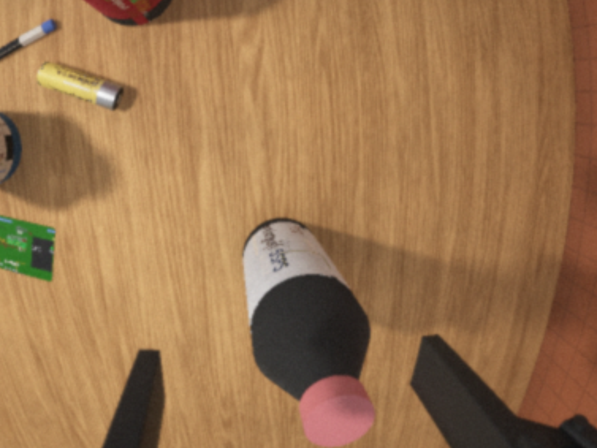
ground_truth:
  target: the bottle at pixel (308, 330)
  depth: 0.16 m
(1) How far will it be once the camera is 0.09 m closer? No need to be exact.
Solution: 0.07 m
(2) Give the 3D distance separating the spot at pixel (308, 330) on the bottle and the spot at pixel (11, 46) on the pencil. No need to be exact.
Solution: approximately 0.28 m
